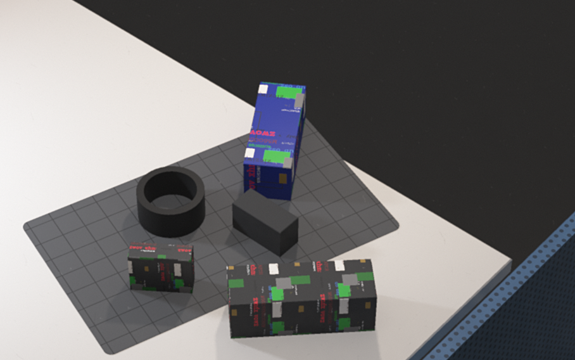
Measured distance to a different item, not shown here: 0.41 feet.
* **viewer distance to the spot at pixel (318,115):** 11.8 feet
